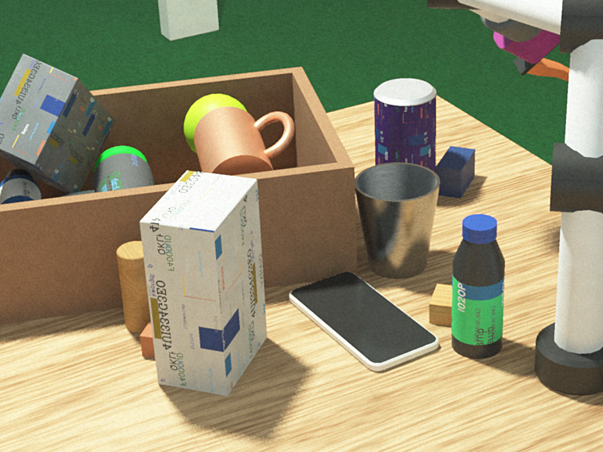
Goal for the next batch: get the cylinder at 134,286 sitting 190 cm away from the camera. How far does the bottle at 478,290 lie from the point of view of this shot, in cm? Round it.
117 cm
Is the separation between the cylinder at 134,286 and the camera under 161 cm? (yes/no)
yes
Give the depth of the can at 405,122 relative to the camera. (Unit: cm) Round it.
142 cm
